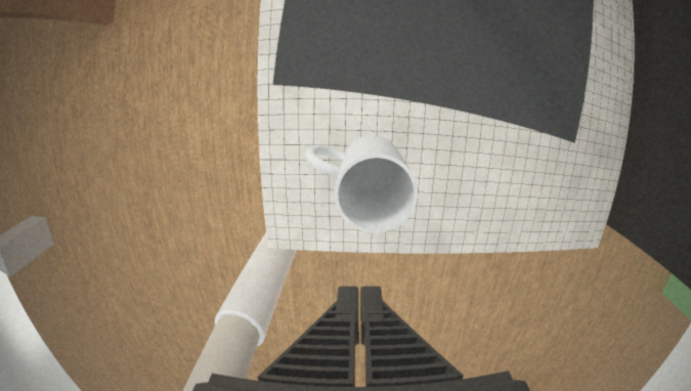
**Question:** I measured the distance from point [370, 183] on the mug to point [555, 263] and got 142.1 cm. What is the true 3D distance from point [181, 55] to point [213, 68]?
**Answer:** 17.5 cm

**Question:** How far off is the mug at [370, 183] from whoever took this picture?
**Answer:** 34.4 cm

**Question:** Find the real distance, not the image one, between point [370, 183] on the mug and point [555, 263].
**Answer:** 142.1 cm

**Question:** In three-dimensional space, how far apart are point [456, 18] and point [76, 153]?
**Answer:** 187.4 cm

